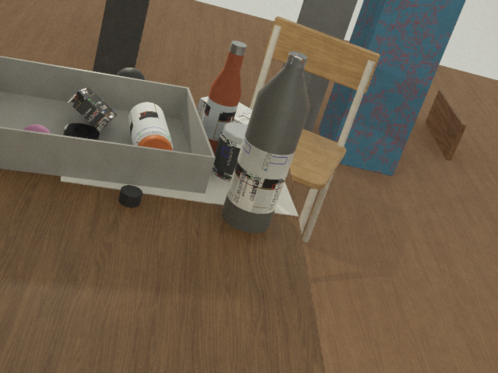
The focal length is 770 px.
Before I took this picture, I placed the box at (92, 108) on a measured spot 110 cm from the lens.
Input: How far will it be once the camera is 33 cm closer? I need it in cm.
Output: 77 cm
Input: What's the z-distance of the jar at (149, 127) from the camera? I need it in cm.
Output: 109 cm
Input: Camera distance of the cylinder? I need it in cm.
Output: 99 cm
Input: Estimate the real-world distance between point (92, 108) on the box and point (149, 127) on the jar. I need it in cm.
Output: 9 cm
